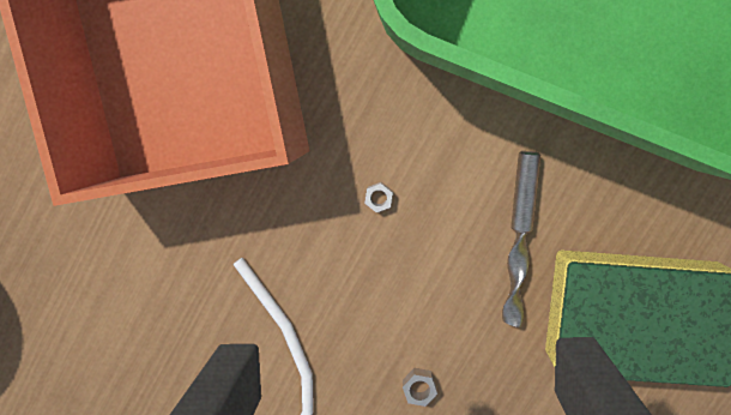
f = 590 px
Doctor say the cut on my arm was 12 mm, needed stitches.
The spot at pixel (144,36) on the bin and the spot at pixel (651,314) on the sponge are 278 mm apart.
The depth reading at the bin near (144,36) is 291 mm.
